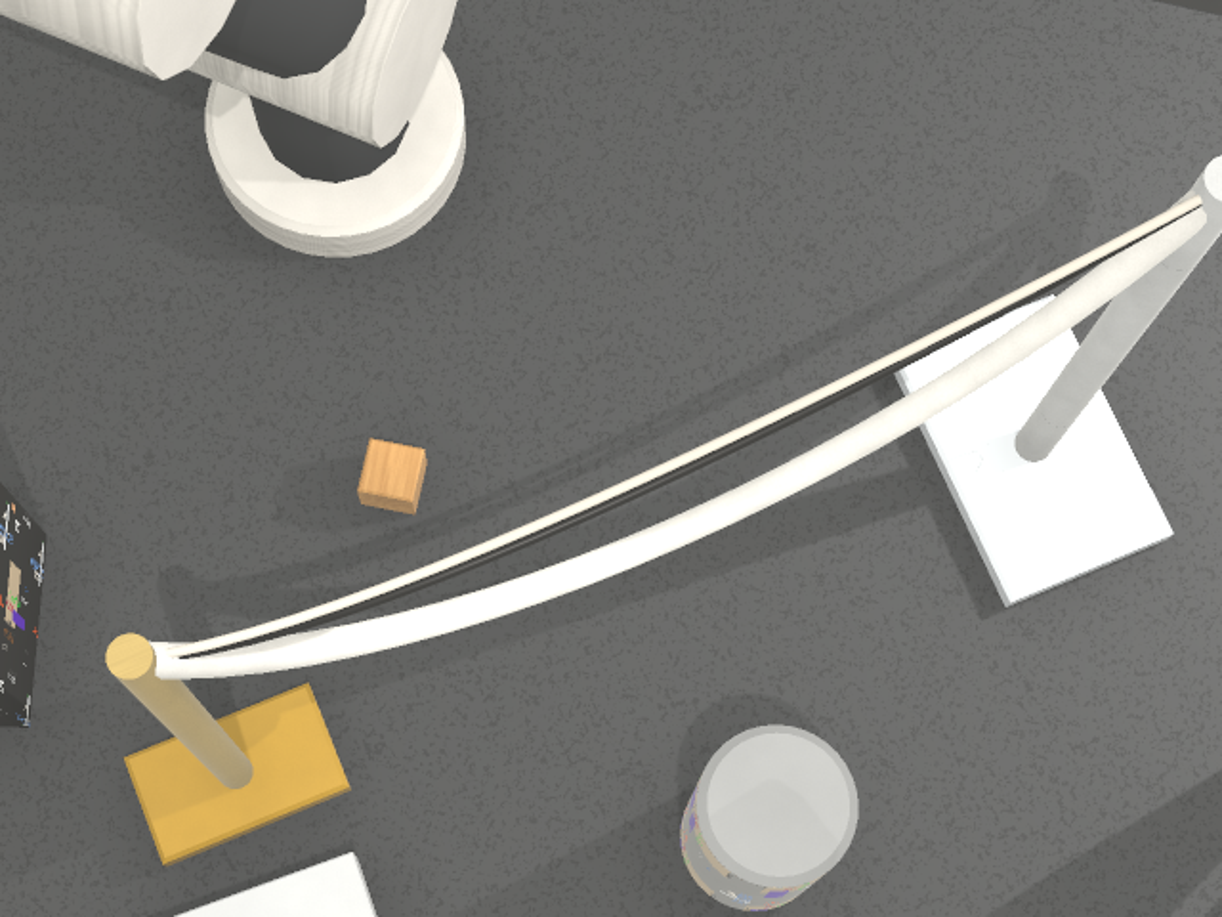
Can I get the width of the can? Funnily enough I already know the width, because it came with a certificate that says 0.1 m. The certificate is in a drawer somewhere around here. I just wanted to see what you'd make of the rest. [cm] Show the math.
True size ~ 10.0 cm (from the question)
There's nothing to calculate: the width is 10.0 cm.
